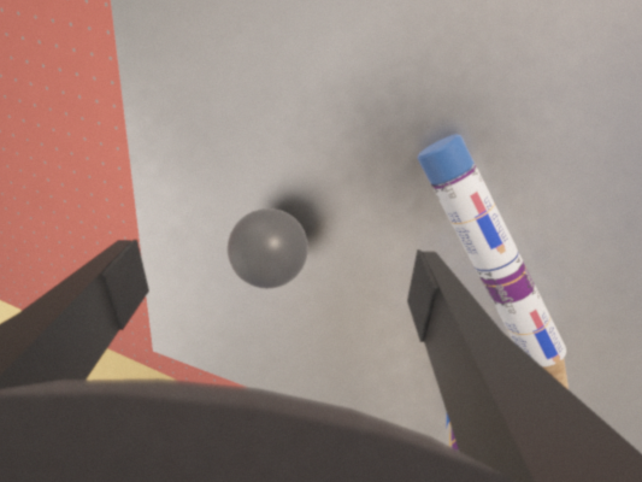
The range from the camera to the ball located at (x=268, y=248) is 6.2 inches.
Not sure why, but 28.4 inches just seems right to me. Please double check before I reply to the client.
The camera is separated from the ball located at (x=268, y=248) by 6.2 inches.
